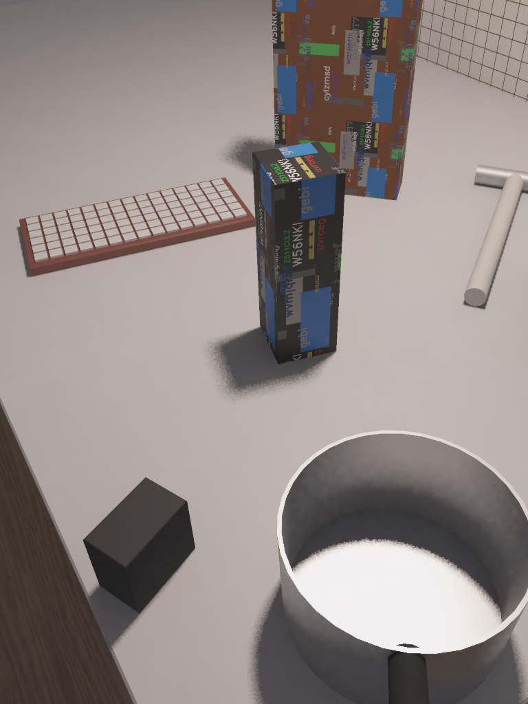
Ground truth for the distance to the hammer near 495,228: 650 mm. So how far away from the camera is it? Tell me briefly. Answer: 650 mm, as you mentioned.
